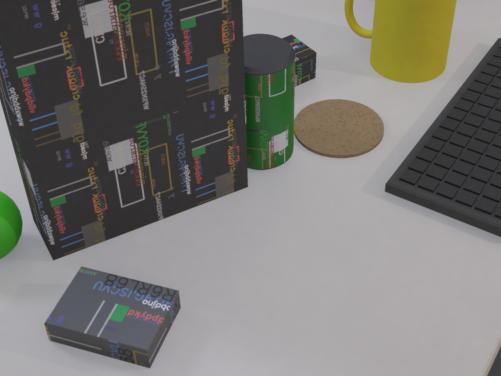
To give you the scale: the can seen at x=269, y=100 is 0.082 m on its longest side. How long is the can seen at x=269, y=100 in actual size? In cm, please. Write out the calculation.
Actual span = 8.2 cm, as given
There's nothing to calculate: the length is 8.2 cm.
